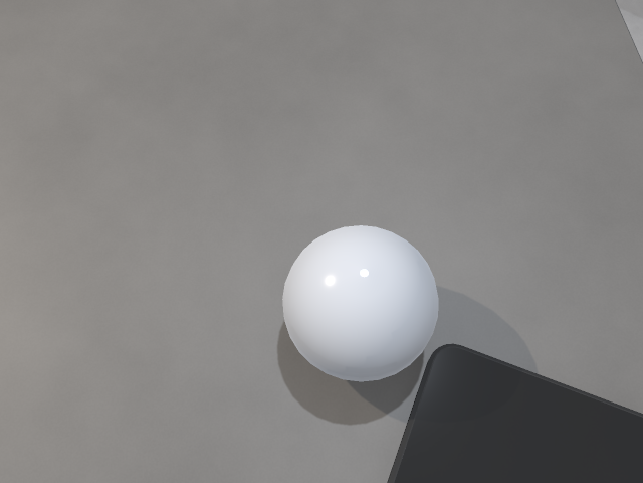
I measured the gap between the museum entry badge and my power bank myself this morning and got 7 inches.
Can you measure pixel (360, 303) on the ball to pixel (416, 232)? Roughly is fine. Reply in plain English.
Just about 3 inches.
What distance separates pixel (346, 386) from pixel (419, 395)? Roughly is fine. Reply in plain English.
About 1 inch, straight-line.
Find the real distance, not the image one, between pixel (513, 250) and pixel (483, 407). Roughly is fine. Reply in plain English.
I'd say 3 inches.
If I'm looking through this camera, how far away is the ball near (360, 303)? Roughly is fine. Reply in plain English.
It's about 8 inches away.
